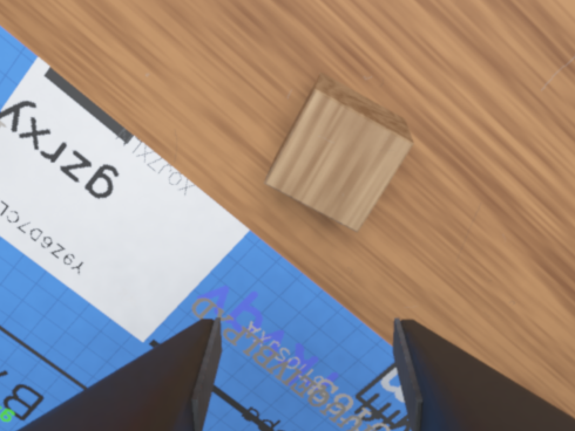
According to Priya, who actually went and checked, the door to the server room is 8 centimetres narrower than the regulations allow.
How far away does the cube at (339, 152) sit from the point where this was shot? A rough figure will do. Approx. 21 centimetres
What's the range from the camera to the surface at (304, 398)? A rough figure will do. Approx. 30 centimetres
